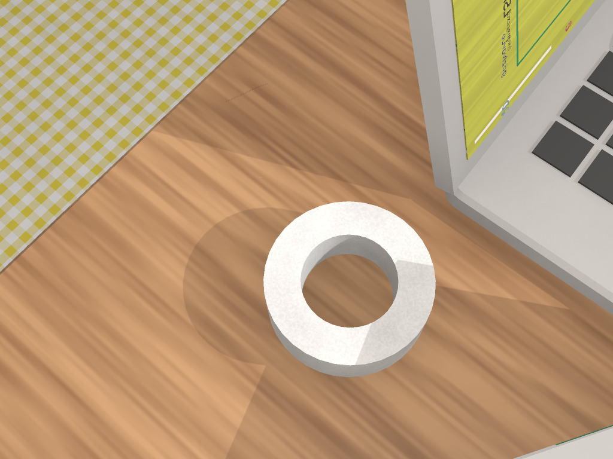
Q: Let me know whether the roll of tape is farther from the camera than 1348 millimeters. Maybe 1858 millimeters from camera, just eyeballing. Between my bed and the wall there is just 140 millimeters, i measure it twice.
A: No.
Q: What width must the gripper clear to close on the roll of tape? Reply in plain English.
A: Around 56 millimeters across.
